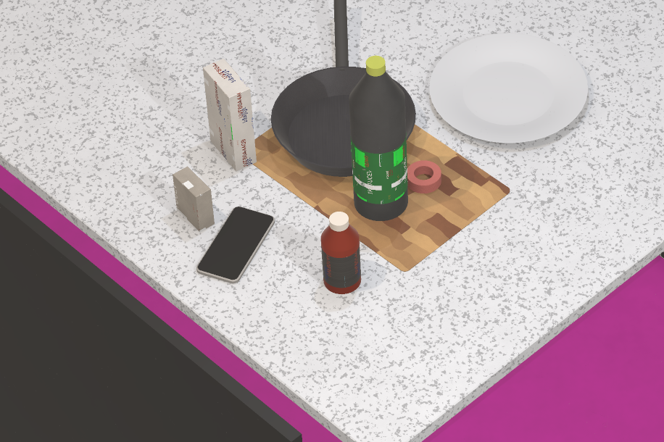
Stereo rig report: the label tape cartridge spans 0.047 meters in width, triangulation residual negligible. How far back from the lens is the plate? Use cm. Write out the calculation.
Actual size ≈ 26.7 cm
Endpoints: (429, 88), (587, 88)
Size in the image = 587 - 429 = 158 px
Focal length ≈ 2590 px
Depth = focal length * actual size / size in the image = 2590 * 26.7 / 158 = 437.7 cm
